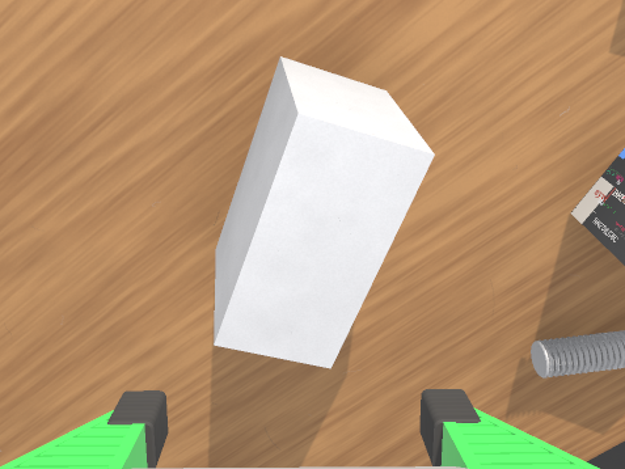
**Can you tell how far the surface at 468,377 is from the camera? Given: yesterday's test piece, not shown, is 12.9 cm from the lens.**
35.6 cm

